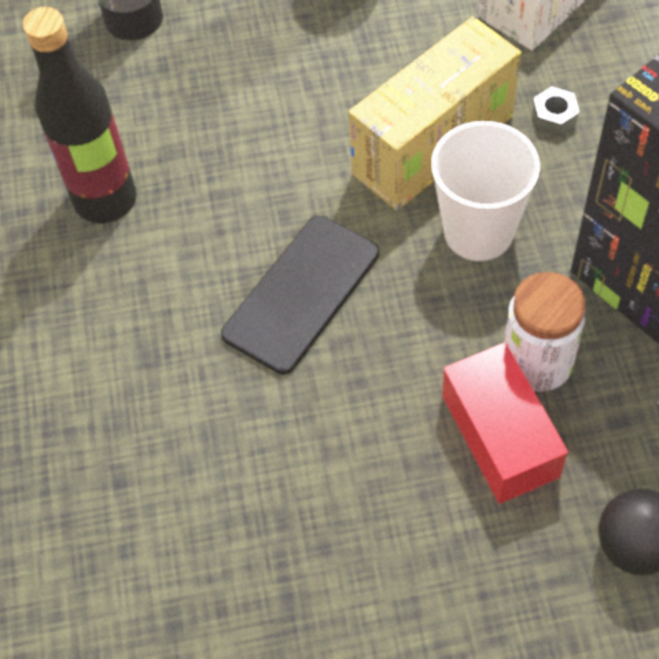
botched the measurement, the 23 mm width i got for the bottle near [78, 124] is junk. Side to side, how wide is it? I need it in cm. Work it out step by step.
Depth ≈ 103.0 cm
Opposite edges: (42, 126), (108, 104)
Span in the image = √((108 - 42)² + (126 - 104)²) = 70 px
Focal length ≈ 1240 px
Physical span = depth × span in the image / focal length = 103.0 × 70 / 1240 = 5.8 cm
